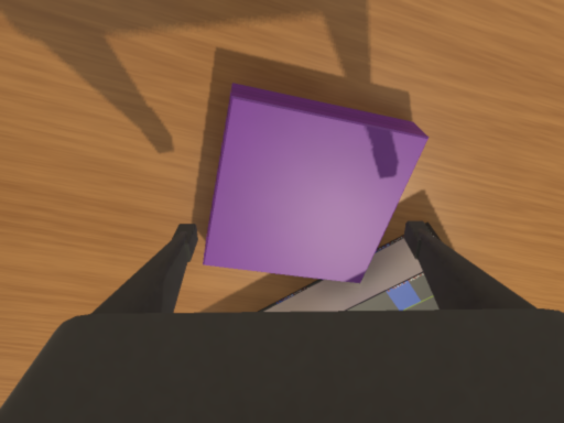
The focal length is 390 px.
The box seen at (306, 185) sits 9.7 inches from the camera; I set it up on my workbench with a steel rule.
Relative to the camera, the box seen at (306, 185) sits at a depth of 9.7 inches.
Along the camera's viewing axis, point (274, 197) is 9.8 inches out.
